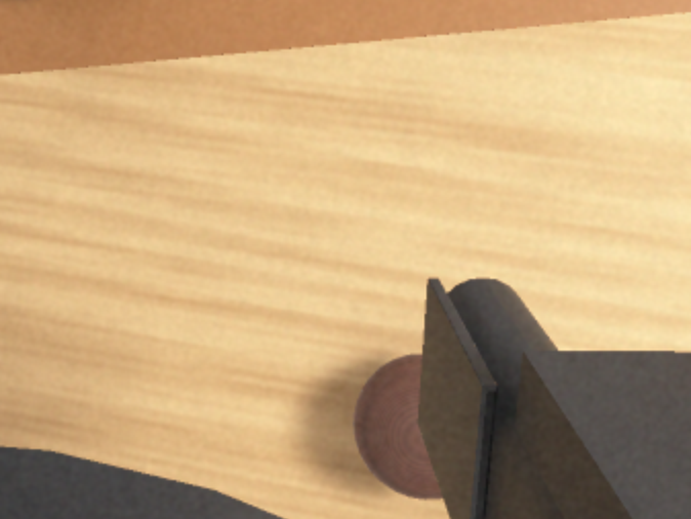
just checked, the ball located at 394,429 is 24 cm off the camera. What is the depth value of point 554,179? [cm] about 27.4 centimetres
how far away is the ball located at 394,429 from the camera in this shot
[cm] 24 centimetres
